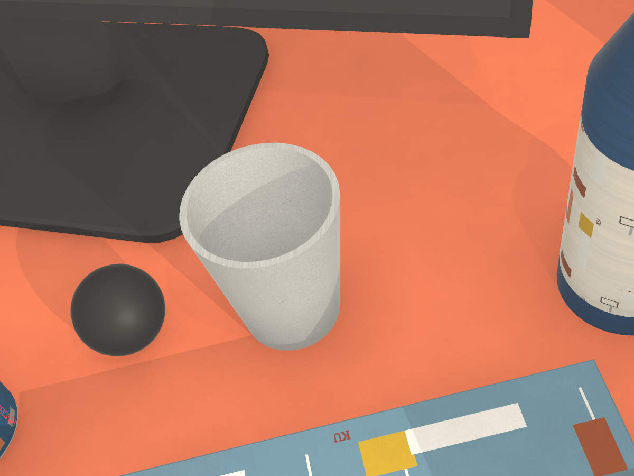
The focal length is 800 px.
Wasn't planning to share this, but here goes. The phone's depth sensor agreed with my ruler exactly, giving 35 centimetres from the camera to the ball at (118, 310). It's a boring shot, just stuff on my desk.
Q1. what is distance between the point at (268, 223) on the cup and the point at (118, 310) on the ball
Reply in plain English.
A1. It comes to 7.7 centimetres.

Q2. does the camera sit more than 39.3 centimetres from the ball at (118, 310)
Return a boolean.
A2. False

